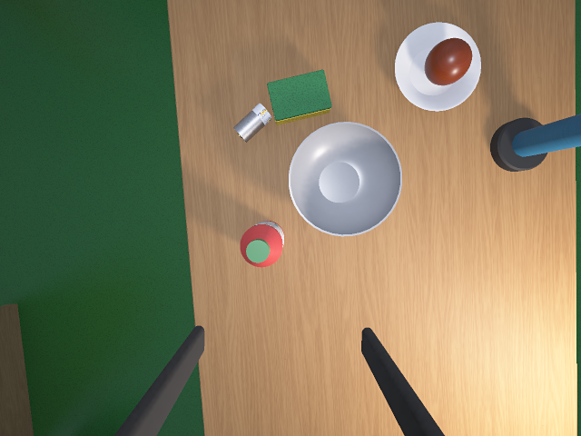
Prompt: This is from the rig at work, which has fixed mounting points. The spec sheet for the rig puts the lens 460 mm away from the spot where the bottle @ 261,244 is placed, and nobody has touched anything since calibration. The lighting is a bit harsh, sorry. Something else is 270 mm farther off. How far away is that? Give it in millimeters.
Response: 730

